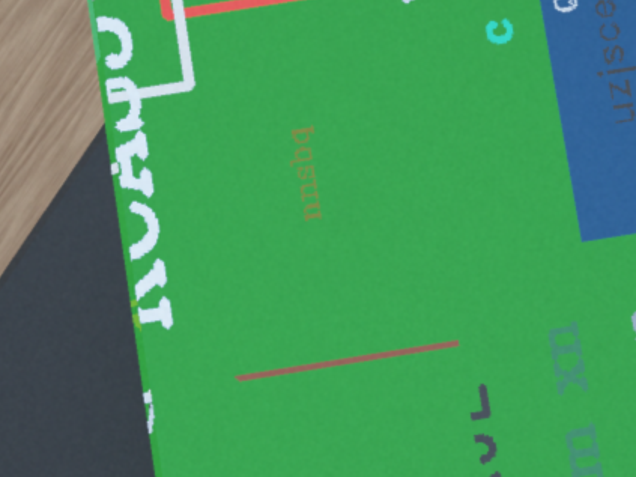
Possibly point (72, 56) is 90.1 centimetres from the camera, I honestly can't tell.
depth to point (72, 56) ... 120.5 centimetres
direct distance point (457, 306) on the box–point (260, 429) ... 2.3 centimetres
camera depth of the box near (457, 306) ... 17.7 centimetres
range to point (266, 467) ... 17.6 centimetres
